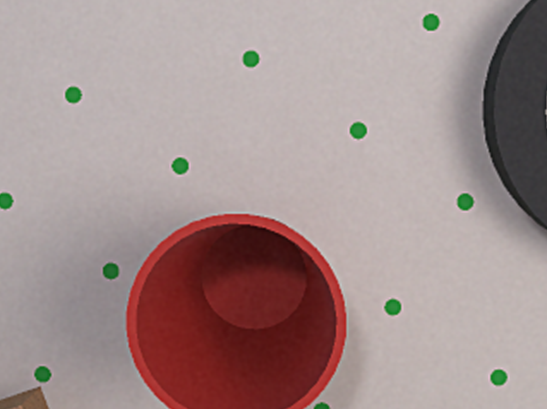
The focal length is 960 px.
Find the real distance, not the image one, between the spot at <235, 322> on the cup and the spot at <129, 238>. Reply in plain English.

They're about 5.3 cm apart.

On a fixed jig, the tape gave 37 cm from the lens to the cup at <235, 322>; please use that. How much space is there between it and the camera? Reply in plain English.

The stated value is 37 cm.

